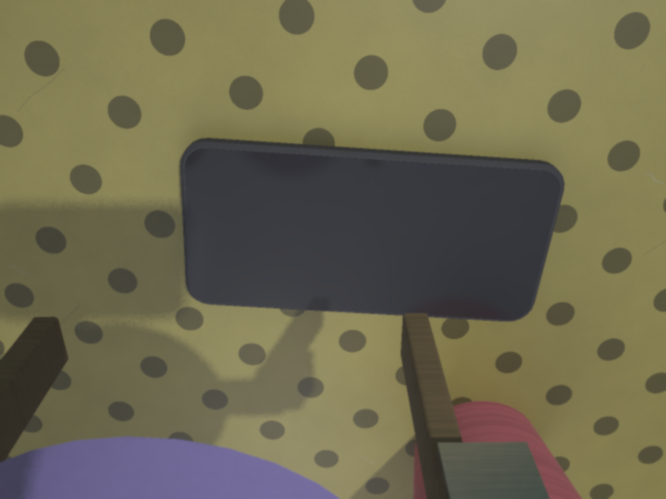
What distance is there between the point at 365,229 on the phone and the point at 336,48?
About 6.7 cm

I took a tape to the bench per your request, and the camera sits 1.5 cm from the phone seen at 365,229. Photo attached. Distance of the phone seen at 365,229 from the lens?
About 22.8 cm, going by the photo. Is 1.5 cm a typo?

